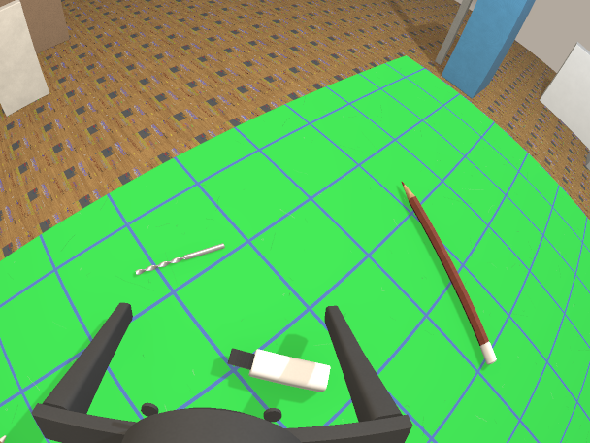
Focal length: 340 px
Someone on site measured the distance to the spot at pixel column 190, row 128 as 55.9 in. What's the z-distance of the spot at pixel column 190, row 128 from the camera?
55.9 in
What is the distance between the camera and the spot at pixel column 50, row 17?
58.4 in
